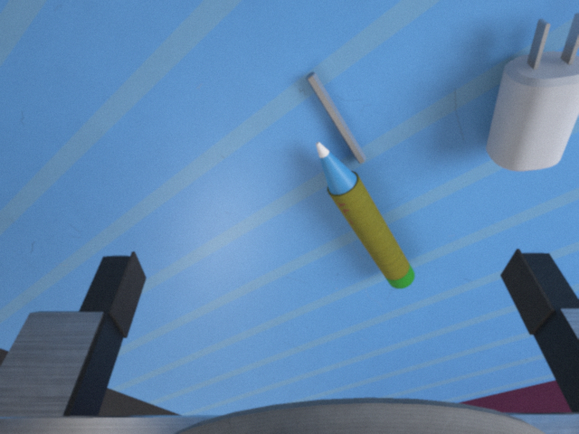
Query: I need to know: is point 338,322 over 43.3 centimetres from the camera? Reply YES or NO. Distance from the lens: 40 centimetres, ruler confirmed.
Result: NO.
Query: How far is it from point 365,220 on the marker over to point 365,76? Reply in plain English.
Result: Straight line: 9.5 centimetres.
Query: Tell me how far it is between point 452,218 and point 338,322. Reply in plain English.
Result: It comes to 17 centimetres.
